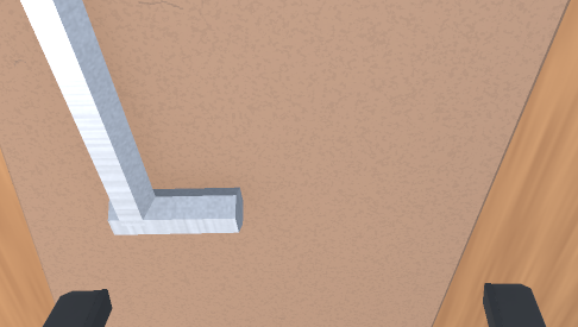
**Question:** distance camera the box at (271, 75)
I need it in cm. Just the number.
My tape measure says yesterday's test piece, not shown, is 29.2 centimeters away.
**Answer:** 12.5

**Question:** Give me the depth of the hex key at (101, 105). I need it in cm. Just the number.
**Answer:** 12.3

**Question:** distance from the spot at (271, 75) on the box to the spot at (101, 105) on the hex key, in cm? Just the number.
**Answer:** 3

